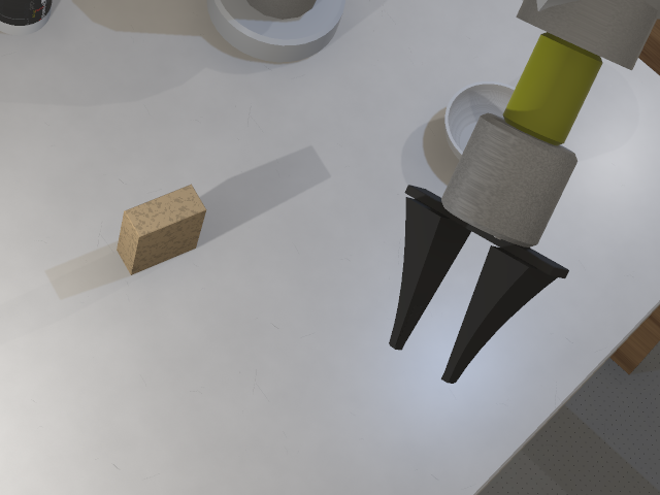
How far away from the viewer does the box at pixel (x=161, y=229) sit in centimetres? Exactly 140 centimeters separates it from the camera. 140 cm
